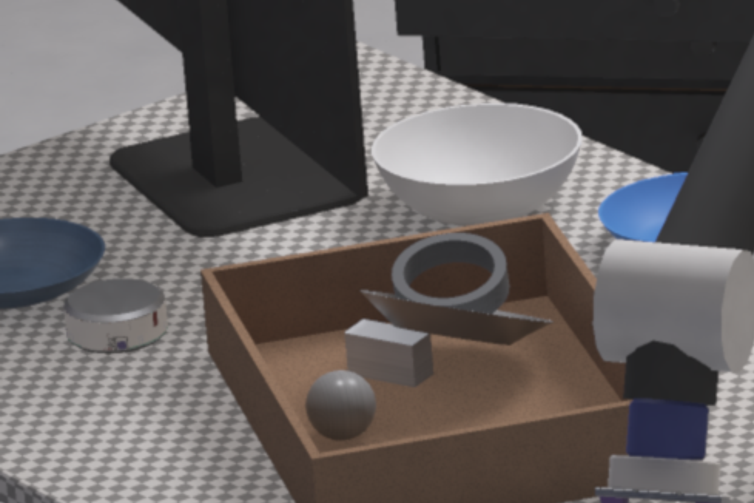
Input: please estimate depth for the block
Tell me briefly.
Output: The range from the camera to the block is 559cm.
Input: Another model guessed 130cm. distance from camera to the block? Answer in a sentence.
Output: Relative to the camera, the block sits at a depth of 559cm.
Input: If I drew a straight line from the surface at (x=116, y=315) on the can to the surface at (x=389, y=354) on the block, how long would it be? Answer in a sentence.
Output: Going straight from the surface at (x=116, y=315) on the can to the surface at (x=389, y=354) on the block covers 25cm.
